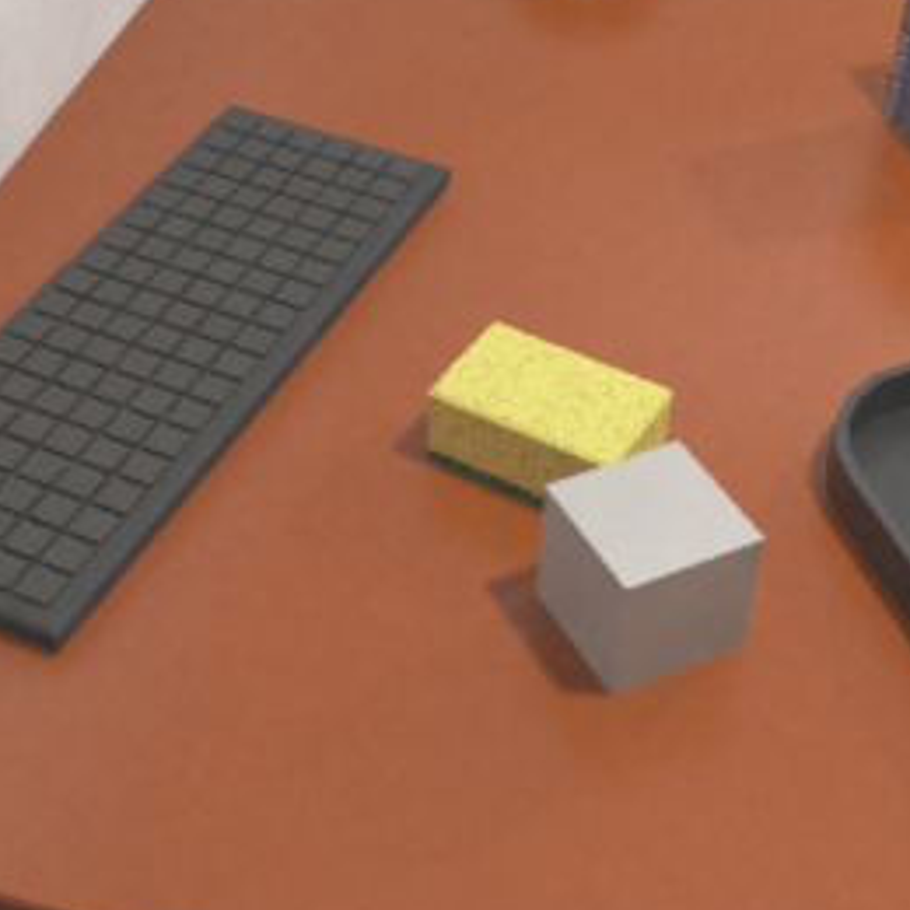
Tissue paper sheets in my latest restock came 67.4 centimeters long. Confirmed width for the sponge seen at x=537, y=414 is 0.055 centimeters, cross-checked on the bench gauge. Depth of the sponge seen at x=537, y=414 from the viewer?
79.9 centimeters

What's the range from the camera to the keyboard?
85 centimeters

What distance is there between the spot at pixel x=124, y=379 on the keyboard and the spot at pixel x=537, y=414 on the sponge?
18.6 centimeters

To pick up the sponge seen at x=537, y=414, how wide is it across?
It looks closer to 8.7 centimeters, so I'd double-check that 0.055 centimeters.

